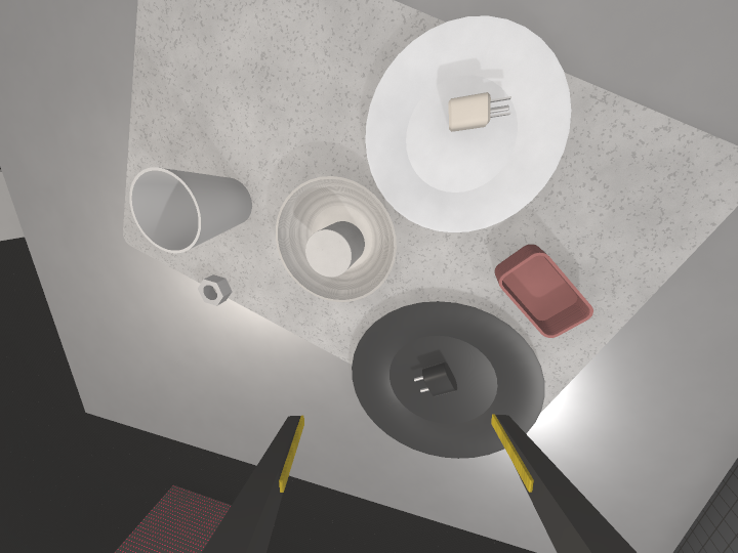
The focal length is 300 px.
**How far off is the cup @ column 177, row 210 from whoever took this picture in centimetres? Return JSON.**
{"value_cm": 37.2}

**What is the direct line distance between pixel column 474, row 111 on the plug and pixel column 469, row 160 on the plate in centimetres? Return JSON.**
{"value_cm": 5.4}

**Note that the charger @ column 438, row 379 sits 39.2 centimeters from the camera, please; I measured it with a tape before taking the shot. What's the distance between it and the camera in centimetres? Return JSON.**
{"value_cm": 39.2}

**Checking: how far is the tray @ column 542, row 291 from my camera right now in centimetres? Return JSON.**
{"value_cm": 34.9}

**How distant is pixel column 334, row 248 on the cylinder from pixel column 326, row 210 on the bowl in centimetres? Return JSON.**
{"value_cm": 7.1}

